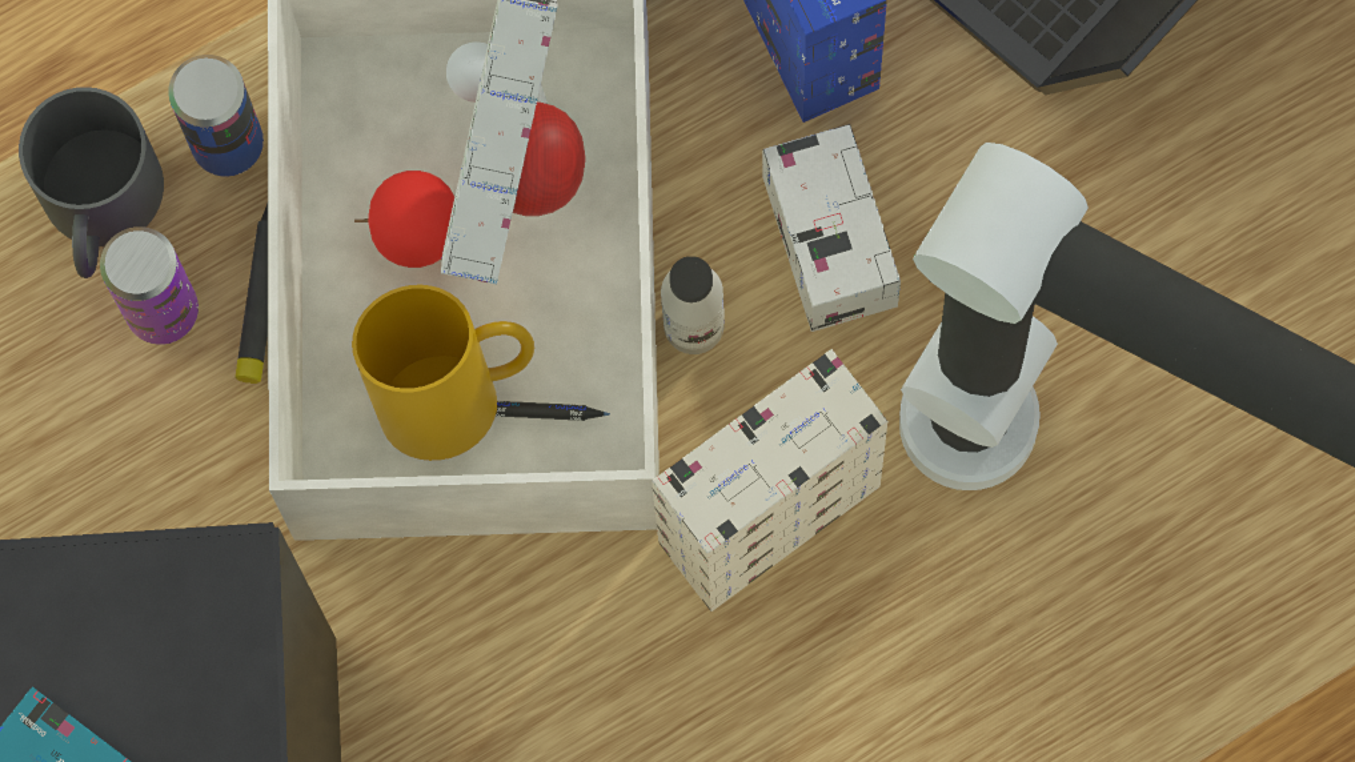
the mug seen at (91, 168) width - 0.09 metres.
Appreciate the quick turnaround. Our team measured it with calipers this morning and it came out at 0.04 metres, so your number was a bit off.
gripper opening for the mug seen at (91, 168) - 0.04 metres.
